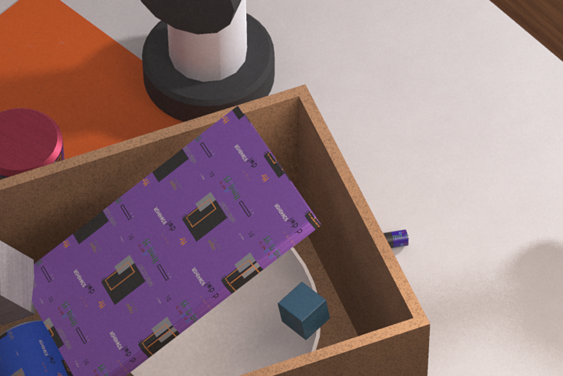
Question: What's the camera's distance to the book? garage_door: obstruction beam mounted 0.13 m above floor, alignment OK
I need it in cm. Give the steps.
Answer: Physical size ≈ 22.5 cm
Edges: (53, 339), (279, 165)
Size in the image = √((279 - 53)² + (339 - 165)²) = 285 px
Focal length ≈ 3220 px
Distance = focal length × physical size / size in the image = 3220 × 22.5 / 285 = 254.2 cm
